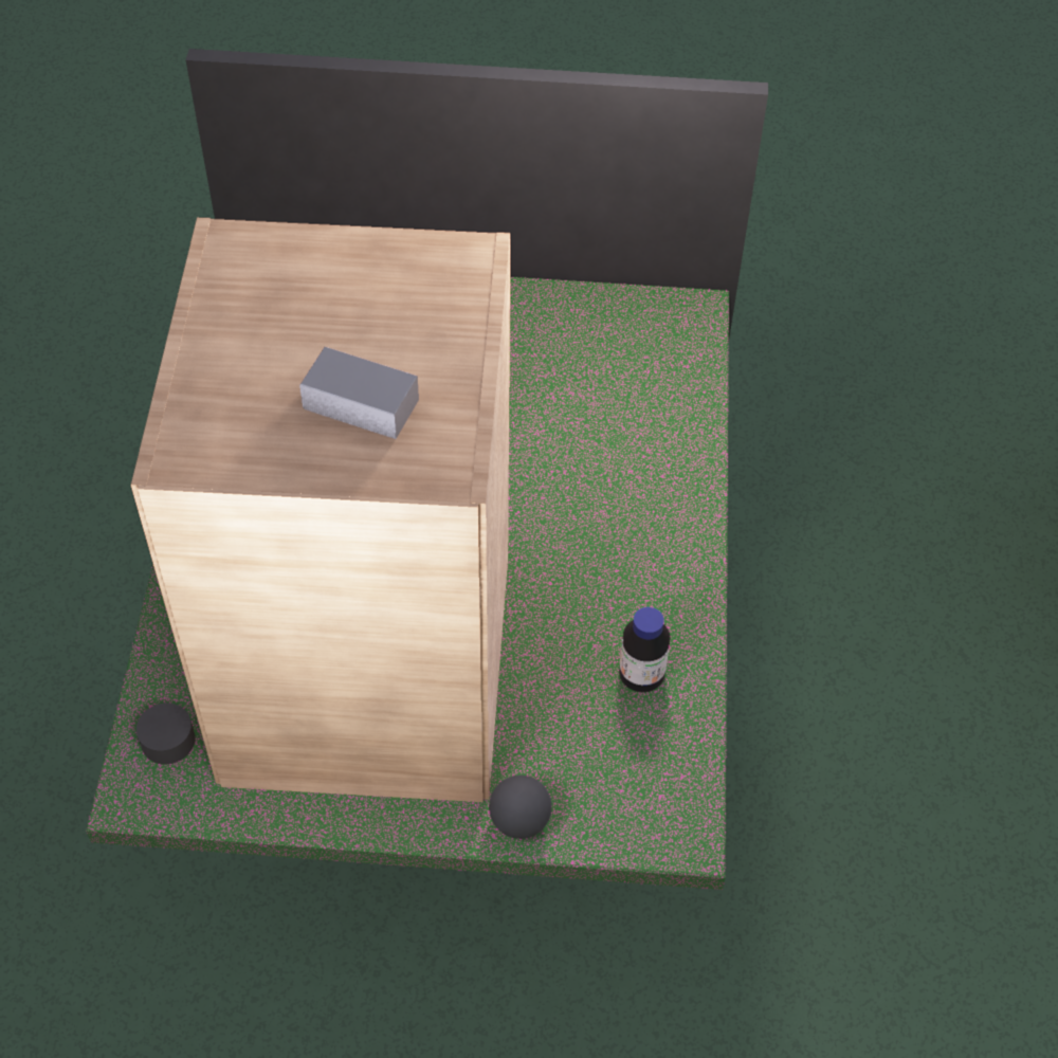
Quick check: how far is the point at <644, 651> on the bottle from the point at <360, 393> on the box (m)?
0.51

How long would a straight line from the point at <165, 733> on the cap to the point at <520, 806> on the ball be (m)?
0.36

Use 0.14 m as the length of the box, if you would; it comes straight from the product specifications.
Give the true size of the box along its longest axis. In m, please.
0.14

